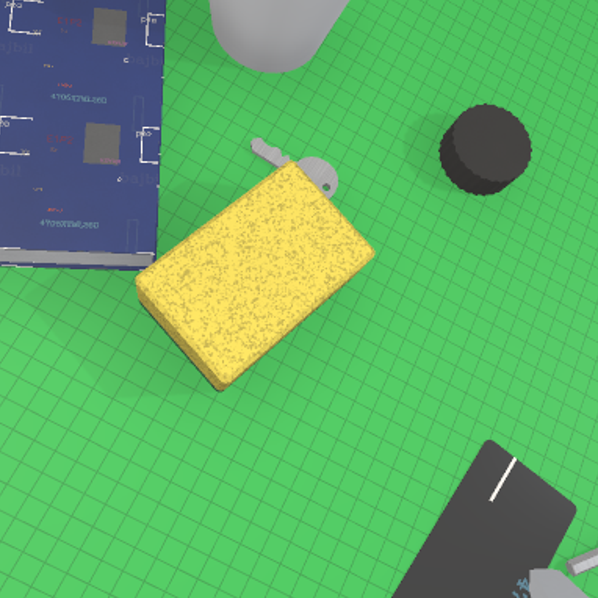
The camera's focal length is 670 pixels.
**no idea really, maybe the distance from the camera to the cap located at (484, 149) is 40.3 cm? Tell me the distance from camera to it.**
32.7 cm

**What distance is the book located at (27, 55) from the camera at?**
28.6 cm

